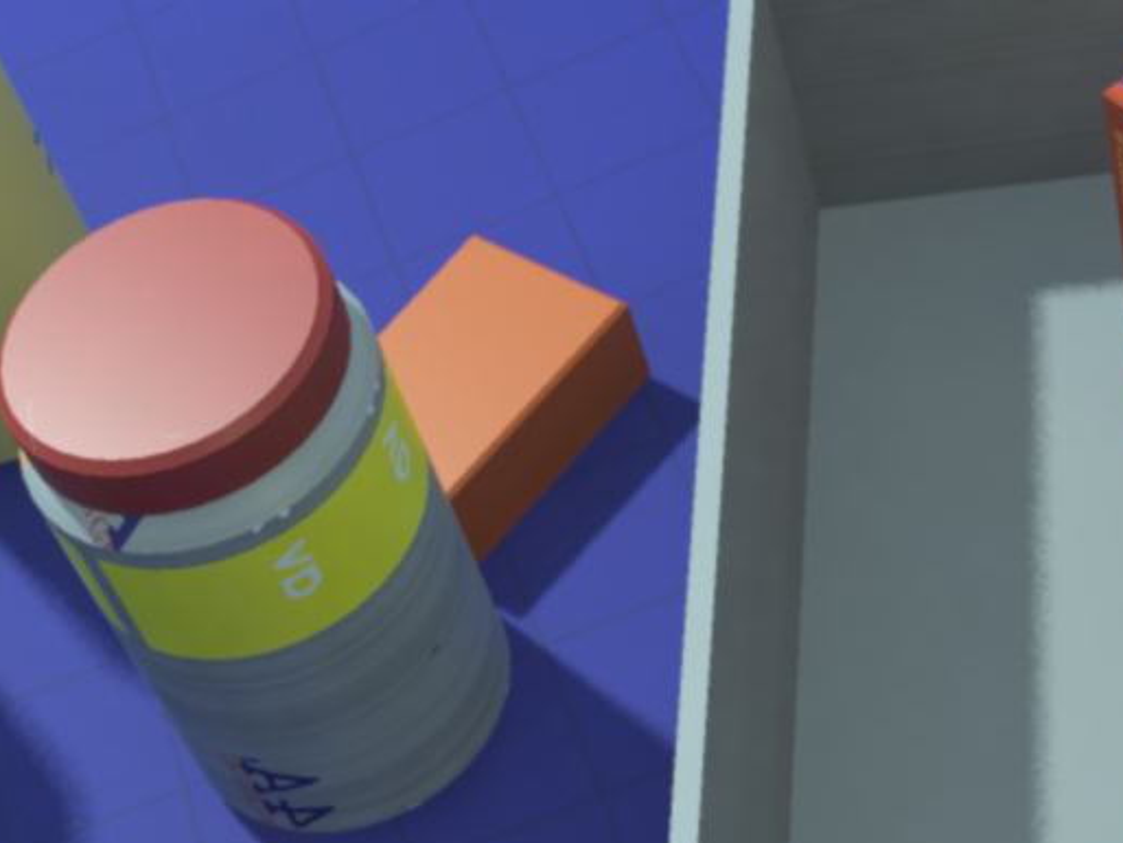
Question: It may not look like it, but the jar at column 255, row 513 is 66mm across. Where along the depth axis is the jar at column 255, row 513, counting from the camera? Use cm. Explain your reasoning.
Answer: True span = 6.6 cm (from the question)
Edges: (94, 599), (419, 436)
Span in pixels = sqrt((419 - 94)**2 + (599 - 436)**2) = 364 px
Focal length ~ 2920 px
Depth = focal length * true span / span in pixels = 2920 * 6.6 / 364 = 52.9 cm
